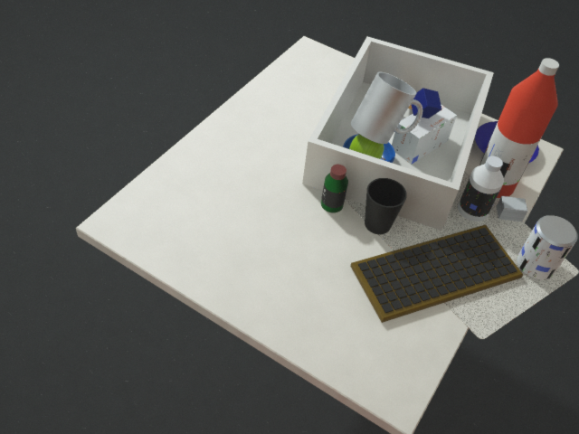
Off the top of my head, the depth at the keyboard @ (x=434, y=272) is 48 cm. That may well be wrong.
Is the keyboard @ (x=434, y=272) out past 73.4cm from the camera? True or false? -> True.
